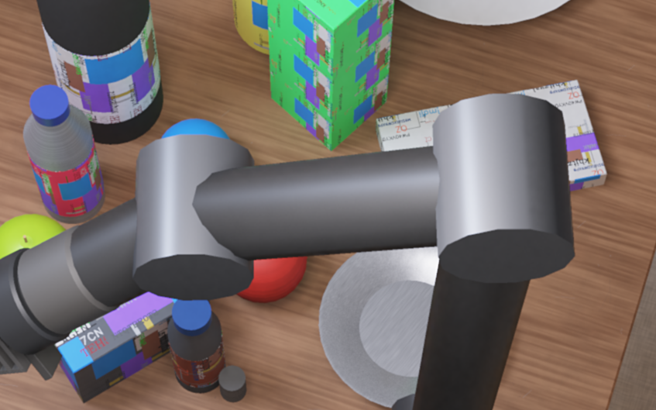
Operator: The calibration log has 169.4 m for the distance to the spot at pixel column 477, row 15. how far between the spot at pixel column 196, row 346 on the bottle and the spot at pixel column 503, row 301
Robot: 48.3 centimeters
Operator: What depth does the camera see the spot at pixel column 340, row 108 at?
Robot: 159.7 centimeters
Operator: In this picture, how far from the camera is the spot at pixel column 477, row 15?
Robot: That 169.4 m doesn't fit this picture. I'd estimate 169.4 centimeters.
